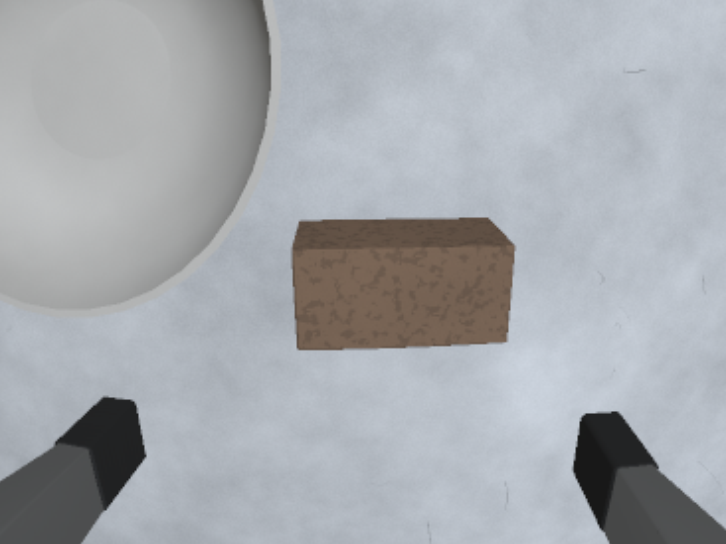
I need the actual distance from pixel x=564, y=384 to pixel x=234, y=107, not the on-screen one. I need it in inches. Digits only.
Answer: 7.6
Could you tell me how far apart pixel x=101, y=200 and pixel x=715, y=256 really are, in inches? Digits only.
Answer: 10.9
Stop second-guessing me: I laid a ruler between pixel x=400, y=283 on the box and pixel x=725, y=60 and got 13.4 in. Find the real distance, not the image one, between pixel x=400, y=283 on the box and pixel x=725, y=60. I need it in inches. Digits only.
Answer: 13.4
